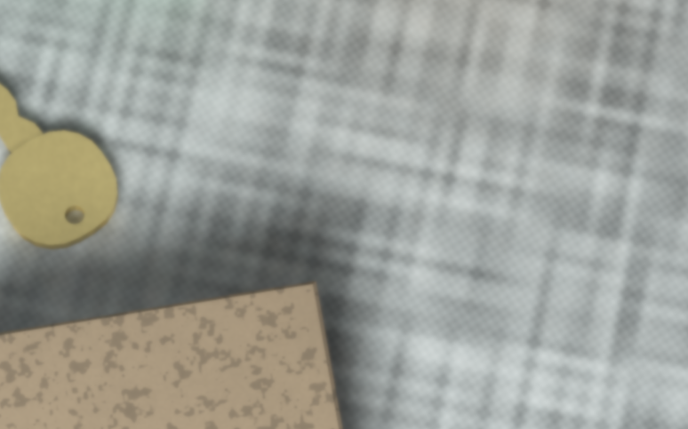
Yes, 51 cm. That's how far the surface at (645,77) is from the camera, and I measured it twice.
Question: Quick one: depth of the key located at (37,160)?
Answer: 50 cm

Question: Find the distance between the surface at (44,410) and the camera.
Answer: 46.9 cm

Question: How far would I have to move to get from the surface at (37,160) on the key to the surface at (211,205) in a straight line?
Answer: 3.2 cm

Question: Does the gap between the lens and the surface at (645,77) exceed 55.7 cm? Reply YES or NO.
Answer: NO

